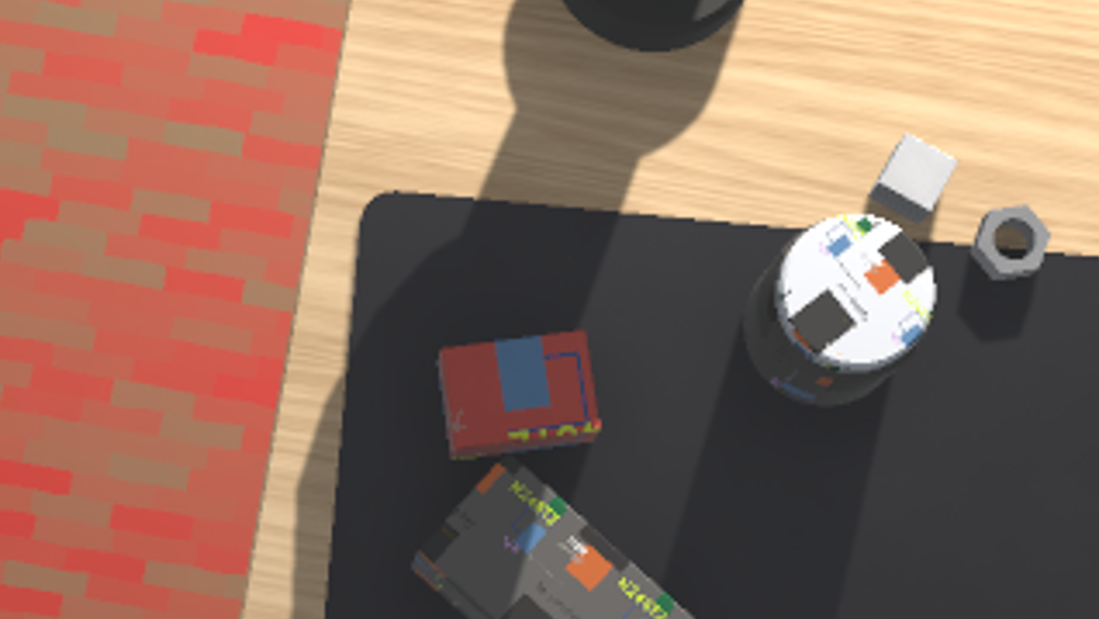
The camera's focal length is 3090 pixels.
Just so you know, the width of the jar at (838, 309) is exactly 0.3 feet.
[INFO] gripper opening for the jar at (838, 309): 0.3 feet
